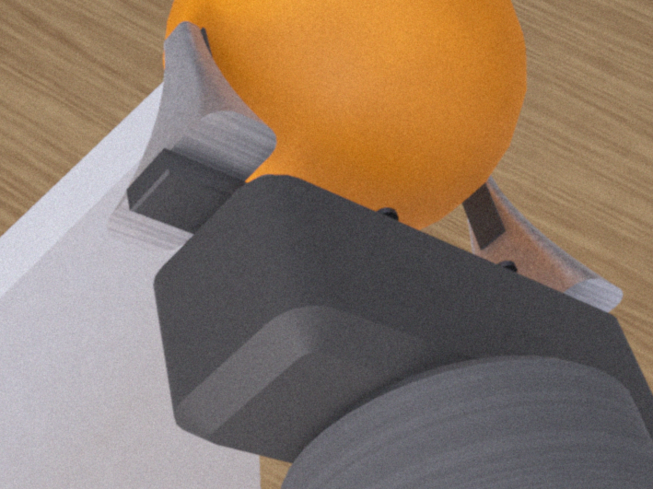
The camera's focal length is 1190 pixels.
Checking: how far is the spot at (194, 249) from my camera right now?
About 0.202 m

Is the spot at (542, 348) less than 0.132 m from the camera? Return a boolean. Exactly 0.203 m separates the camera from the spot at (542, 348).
False

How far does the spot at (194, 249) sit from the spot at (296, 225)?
About 0.02 m

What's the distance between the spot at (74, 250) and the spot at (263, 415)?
About 0.297 m

